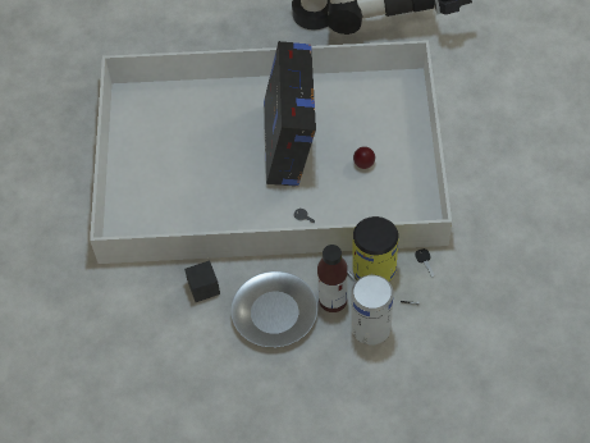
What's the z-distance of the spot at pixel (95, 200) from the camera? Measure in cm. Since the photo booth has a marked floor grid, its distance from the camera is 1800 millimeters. 180 centimetres.
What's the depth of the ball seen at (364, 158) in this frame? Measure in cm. The depth is 187 centimetres.
